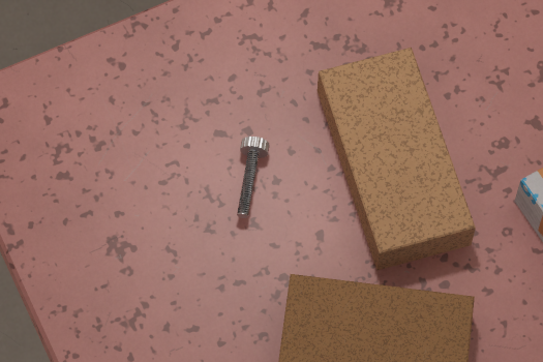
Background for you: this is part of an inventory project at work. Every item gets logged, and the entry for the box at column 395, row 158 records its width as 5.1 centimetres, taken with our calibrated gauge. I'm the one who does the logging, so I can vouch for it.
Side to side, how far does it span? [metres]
0.051
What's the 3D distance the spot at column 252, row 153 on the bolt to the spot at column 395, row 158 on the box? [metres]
0.072
